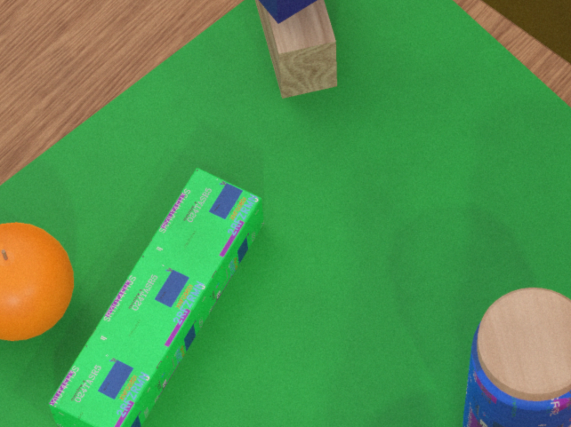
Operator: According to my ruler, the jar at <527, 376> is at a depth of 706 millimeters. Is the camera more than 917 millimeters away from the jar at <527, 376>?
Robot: No.
